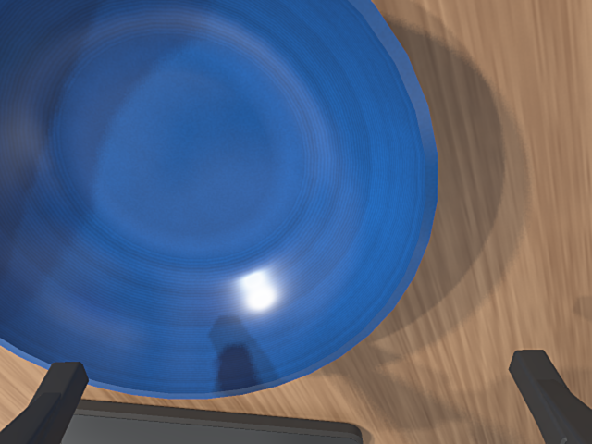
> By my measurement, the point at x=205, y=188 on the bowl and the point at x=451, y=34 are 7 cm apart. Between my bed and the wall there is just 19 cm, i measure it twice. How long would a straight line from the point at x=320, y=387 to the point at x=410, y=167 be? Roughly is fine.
10 cm
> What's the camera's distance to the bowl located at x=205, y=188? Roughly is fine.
12 cm
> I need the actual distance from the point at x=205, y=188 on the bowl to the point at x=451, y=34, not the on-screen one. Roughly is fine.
7 cm
